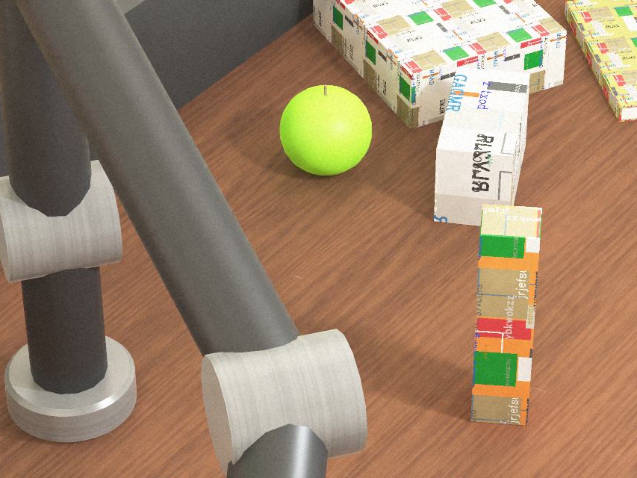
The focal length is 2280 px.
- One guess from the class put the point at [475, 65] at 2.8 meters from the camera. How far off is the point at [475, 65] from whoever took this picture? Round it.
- About 2.1 meters
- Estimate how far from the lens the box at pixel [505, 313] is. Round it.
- About 1.7 meters
